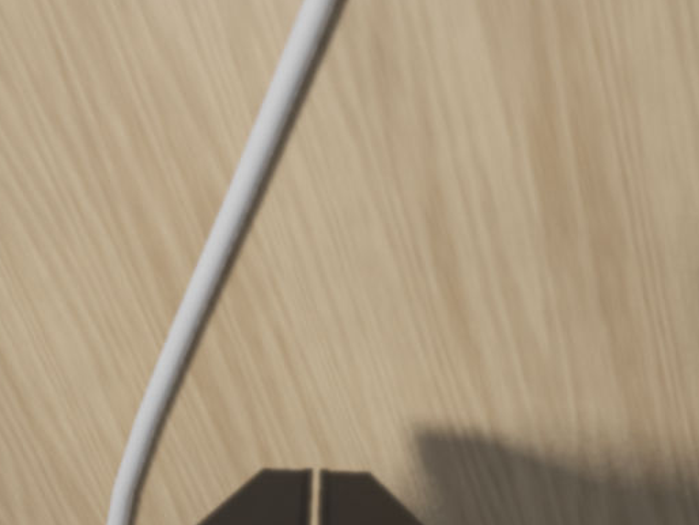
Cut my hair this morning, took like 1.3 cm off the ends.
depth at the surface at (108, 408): 16.7 cm
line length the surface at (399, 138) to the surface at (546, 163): 2.8 cm
